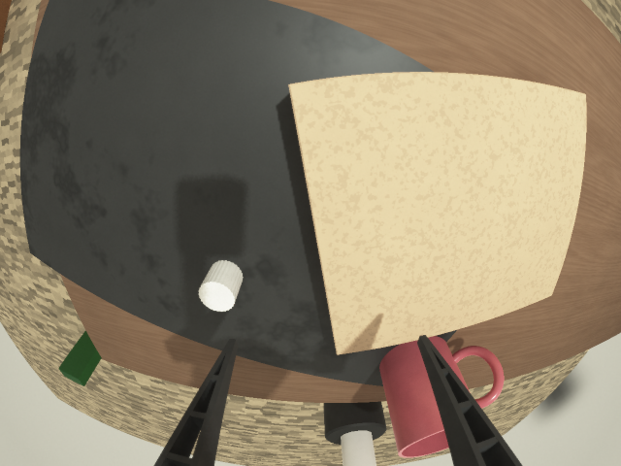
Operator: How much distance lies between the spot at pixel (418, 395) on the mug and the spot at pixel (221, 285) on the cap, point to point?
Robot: Around 177 millimeters.
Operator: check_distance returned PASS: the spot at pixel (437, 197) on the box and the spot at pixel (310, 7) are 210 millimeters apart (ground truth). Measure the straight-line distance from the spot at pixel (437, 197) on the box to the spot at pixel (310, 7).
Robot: The answer is 210 millimeters.
